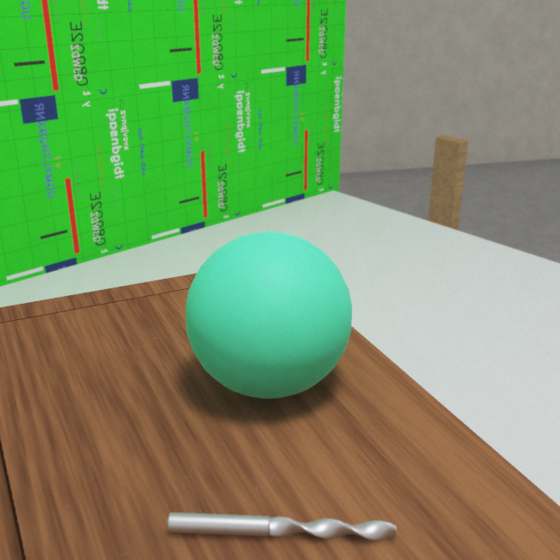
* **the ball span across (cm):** 6
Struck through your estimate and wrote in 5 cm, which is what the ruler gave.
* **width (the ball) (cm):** 5
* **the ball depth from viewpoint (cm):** 21
